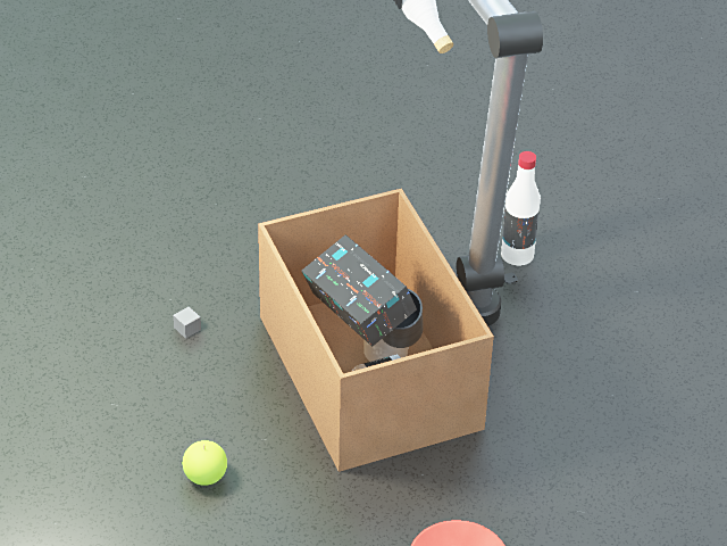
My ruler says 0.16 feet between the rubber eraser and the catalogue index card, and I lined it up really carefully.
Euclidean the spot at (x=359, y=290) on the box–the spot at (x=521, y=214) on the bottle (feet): 1.4
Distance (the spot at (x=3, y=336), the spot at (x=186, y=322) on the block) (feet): 1
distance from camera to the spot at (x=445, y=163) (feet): 12.1
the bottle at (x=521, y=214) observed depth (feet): 11.1
